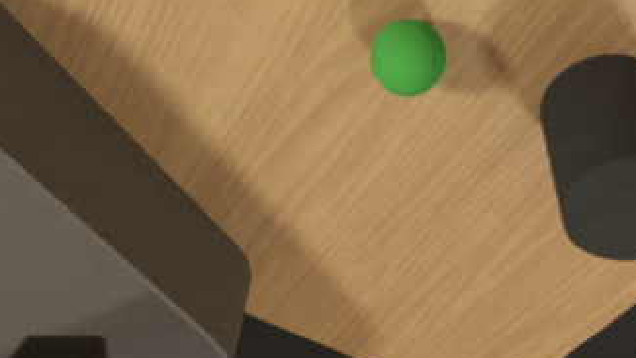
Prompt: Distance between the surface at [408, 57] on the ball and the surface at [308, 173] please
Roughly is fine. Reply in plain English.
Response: Straight line: 8 cm.

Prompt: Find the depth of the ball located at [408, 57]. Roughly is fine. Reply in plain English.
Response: The depth is 23 cm.

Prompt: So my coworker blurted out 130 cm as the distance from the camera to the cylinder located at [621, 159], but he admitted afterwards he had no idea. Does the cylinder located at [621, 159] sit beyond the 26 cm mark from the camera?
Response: no

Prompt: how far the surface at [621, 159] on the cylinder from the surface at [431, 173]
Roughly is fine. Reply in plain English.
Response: Approximately 9 cm.

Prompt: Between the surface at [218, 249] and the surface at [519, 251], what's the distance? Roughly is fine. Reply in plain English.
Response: Around 13 cm, point to point.

